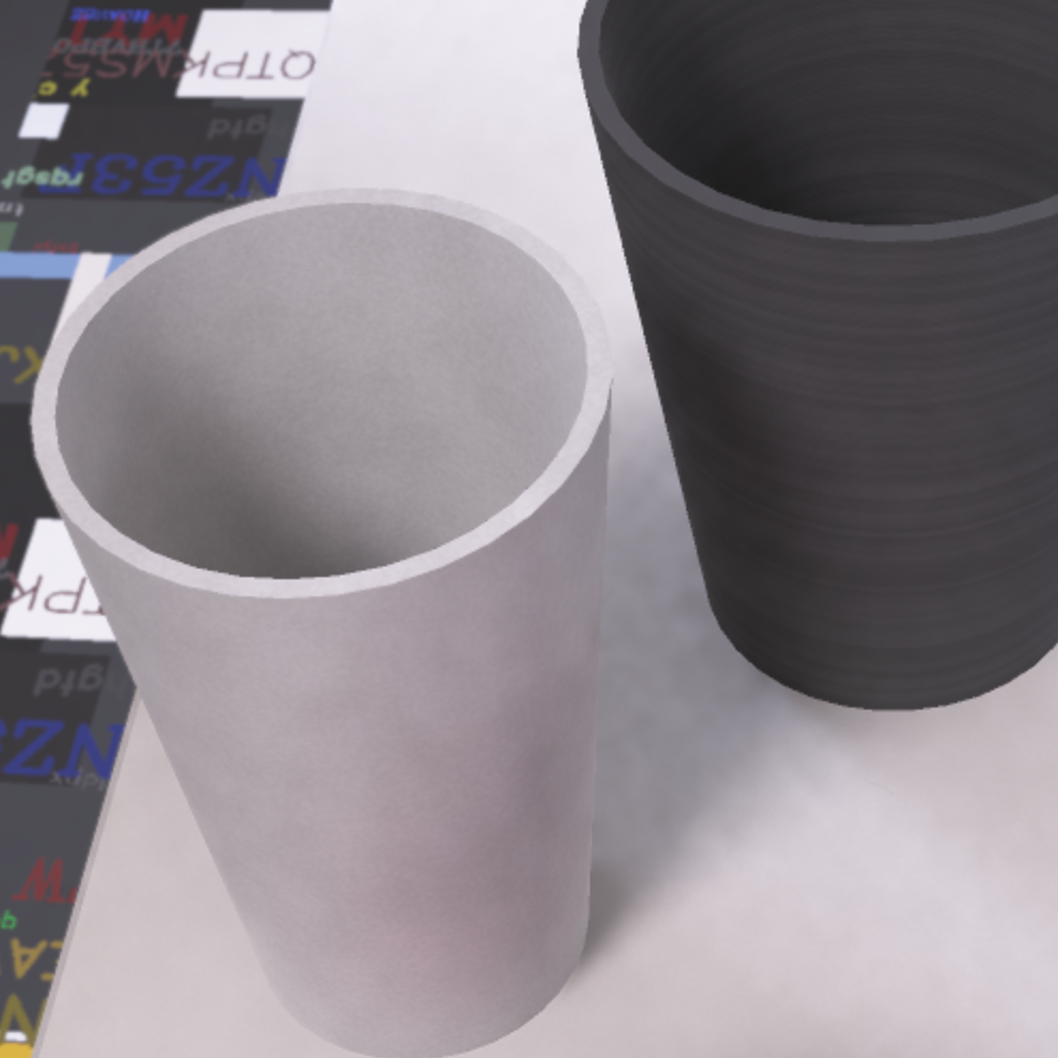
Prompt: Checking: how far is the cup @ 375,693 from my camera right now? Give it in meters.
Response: About 0.373 metres

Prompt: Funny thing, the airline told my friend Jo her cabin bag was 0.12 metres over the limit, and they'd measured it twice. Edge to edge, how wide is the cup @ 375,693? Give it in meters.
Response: About 0.065 metres

